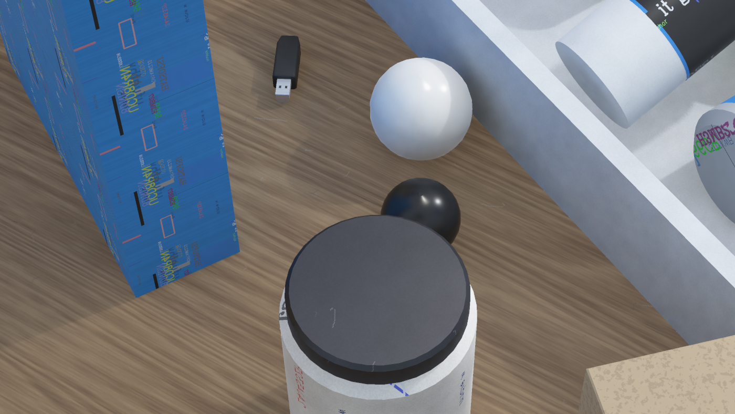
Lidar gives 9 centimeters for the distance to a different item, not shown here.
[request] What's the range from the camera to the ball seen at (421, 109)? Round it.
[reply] Approx. 86 centimeters.
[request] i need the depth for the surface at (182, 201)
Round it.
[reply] Approx. 81 centimeters.
